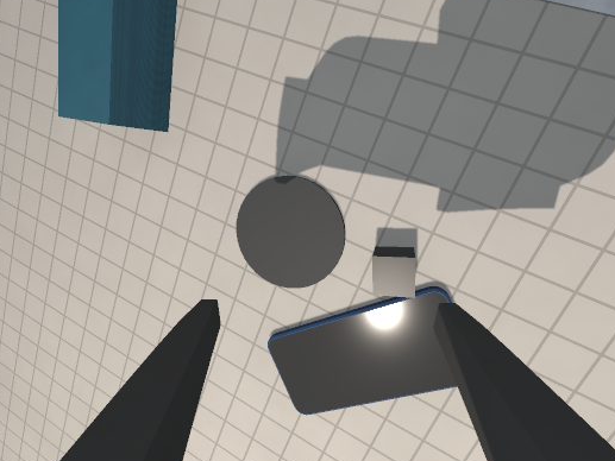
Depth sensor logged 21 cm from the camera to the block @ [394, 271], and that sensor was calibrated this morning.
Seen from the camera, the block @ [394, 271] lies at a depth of 21 cm.
